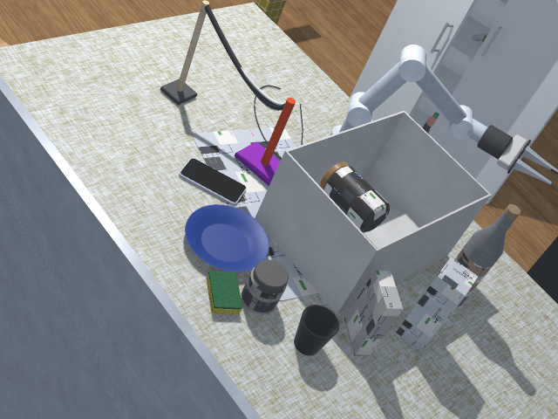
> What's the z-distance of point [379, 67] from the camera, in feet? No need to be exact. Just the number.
11
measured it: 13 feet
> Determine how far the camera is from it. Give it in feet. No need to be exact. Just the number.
13
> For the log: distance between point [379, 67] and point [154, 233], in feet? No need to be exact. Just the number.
7
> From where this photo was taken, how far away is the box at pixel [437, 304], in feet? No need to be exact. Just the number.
6
